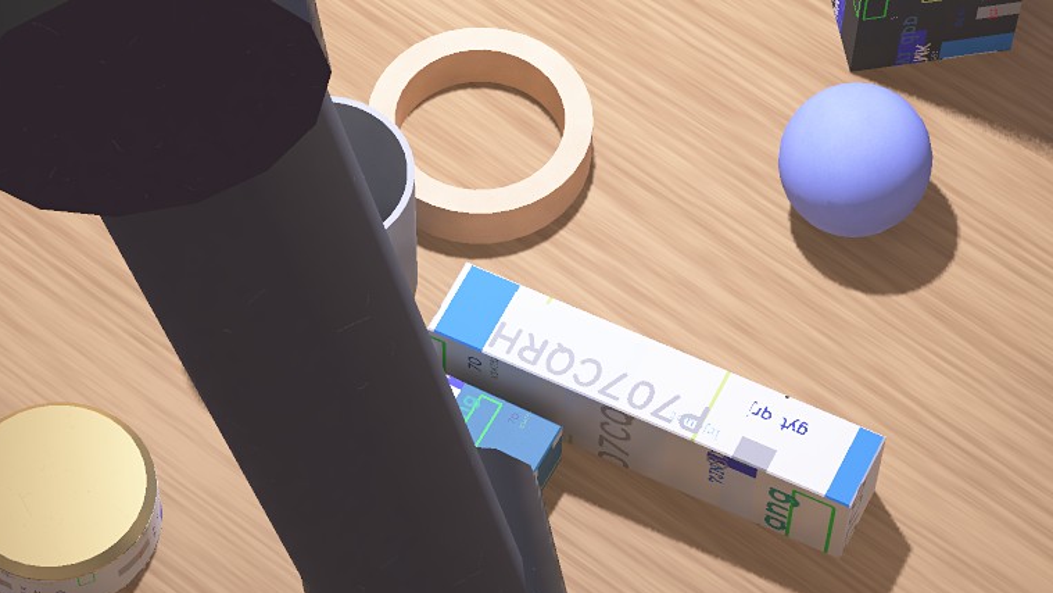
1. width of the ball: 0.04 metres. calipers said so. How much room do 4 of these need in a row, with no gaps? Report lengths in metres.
0.16 metres
